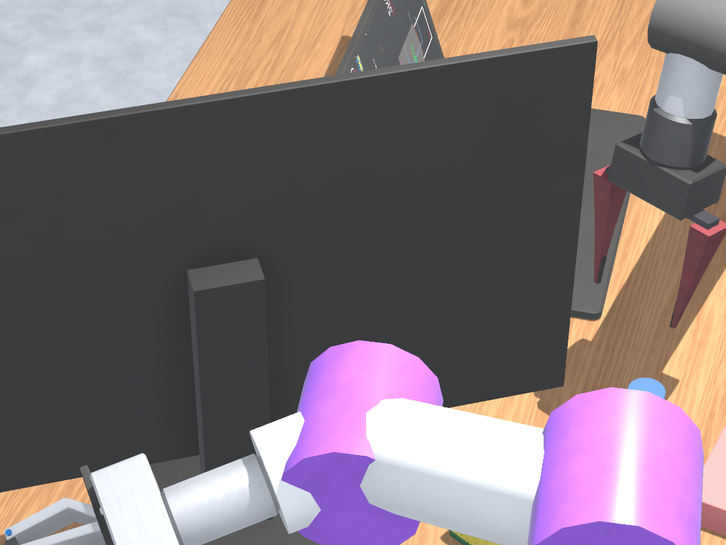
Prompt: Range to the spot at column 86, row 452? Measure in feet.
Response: 5.4

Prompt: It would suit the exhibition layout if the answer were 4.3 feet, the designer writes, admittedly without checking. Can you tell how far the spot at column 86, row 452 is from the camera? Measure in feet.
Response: 5.4

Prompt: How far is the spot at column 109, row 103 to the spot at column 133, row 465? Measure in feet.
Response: 6.5

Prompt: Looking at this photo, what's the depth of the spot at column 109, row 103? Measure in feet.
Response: 11

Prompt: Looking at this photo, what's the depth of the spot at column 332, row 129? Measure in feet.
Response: 4.9

